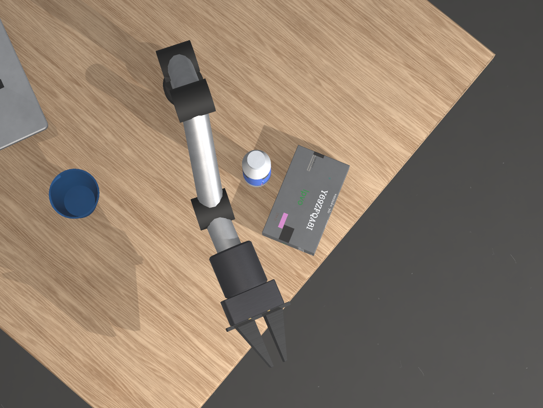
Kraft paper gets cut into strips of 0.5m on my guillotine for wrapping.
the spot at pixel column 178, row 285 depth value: 2.7m.
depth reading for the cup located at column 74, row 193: 2.7m.
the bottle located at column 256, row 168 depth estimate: 2.6m.
